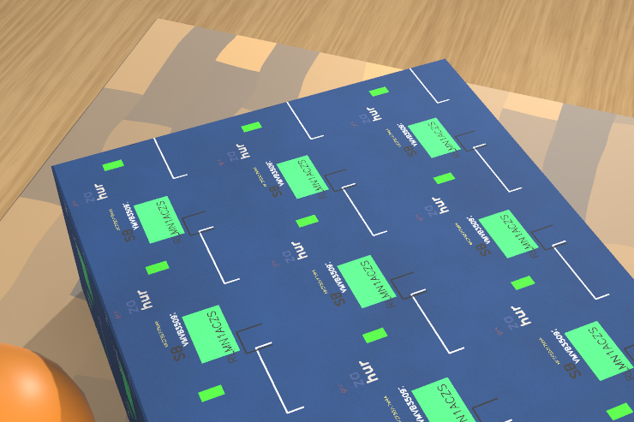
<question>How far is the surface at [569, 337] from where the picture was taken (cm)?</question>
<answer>Roughly 34.4 centimeters from the viewpoint.</answer>
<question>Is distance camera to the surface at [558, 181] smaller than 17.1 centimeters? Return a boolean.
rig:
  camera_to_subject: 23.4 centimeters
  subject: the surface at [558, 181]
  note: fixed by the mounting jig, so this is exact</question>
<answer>False</answer>
